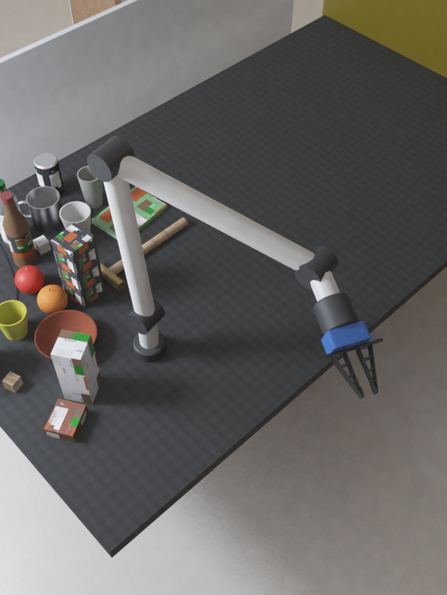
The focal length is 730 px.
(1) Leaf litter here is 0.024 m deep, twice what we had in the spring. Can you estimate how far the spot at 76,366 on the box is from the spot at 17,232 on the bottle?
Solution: Straight line: 0.46 m.
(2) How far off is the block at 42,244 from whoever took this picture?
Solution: The camera is 1.91 m from the block at 42,244.
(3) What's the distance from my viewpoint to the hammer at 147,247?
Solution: 1.92 m or so.
